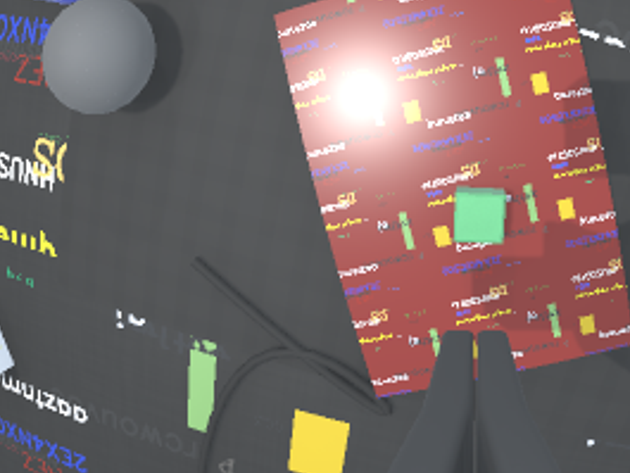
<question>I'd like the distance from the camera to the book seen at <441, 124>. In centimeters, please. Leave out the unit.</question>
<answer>26.4</answer>
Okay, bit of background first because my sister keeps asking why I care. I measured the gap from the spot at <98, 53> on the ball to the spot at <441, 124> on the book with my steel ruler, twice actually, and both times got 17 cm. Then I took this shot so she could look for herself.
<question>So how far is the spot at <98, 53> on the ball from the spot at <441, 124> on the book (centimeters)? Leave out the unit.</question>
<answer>17</answer>
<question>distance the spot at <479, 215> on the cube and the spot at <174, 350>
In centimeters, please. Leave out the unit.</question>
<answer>21.3</answer>
